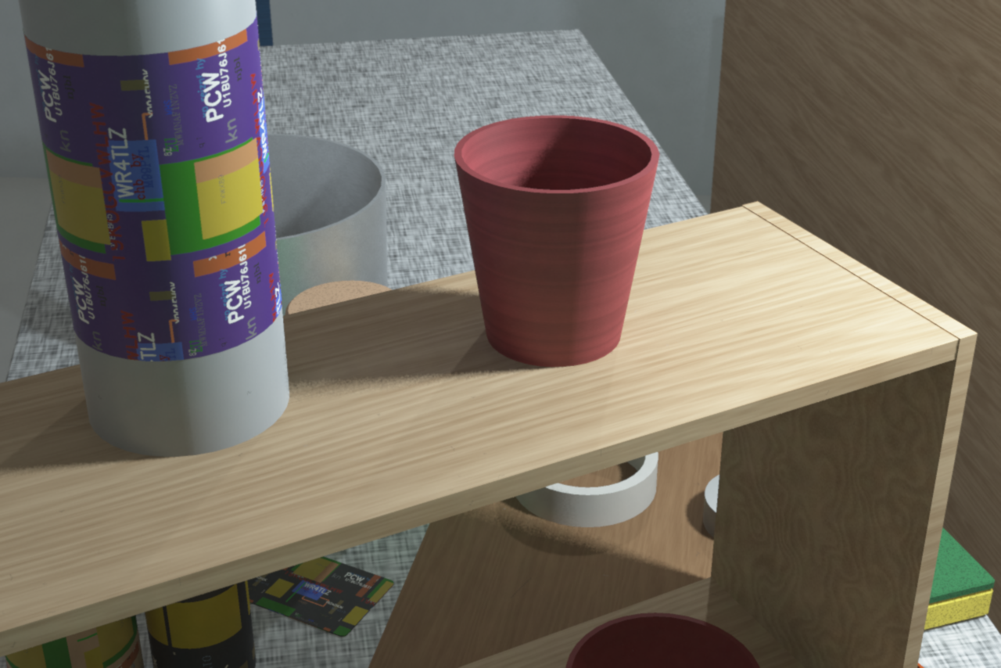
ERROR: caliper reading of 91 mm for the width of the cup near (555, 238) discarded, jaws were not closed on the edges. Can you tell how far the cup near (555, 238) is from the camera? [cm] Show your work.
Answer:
True span ≈ 6.6 cm
Endpoints: (469, 240), (640, 240)
Span in pixels = 640 − 469 = 171 px
Focal length ≈ 1450 px
Distance = focal length × true span ÷ span in pixels = 1450 × 6.6 ÷ 171 = 56.0 cm
